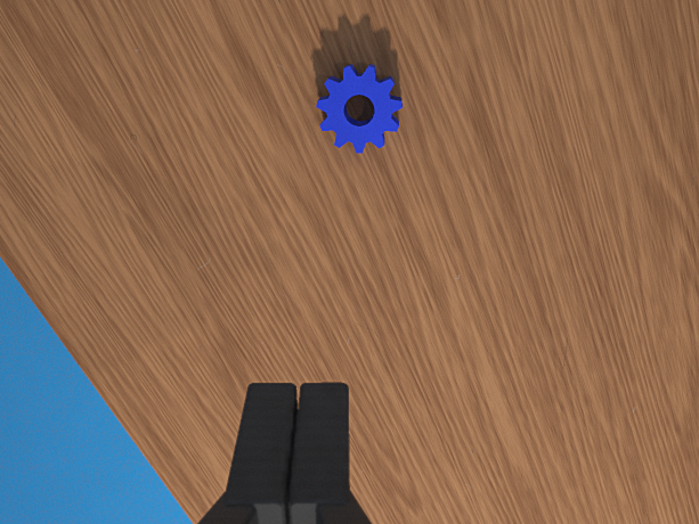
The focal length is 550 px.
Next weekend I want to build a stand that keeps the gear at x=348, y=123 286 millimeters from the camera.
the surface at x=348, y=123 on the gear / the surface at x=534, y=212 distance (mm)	86
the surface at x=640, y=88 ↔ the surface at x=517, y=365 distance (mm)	130
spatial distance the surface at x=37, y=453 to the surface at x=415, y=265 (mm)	1594
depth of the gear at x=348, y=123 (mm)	211
